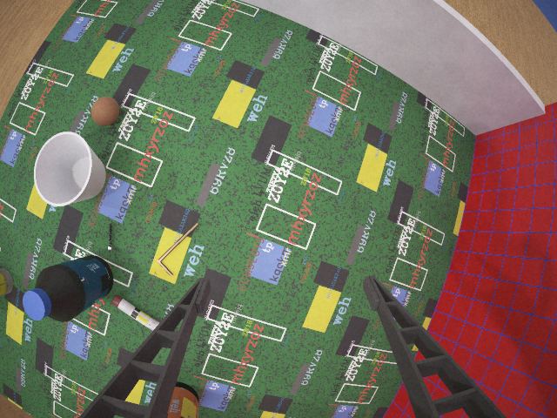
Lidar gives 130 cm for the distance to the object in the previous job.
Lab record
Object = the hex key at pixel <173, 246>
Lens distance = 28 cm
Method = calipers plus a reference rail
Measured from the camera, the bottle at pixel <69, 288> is 17.6 cm away.
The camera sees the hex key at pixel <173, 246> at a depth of 28 cm.
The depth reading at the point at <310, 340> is 31.1 cm.
